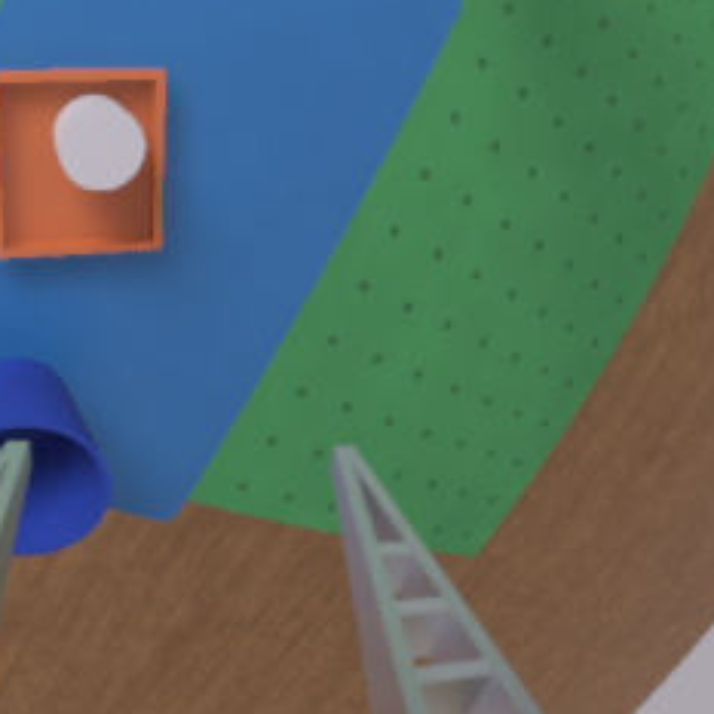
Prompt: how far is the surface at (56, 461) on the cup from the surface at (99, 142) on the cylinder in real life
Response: 182 millimetres

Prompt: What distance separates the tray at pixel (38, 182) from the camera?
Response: 316 millimetres

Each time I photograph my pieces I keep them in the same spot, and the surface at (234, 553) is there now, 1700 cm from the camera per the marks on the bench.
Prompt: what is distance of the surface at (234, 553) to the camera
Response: About 1725 millimetres, going by the photo. Is 1700 cm a typo?

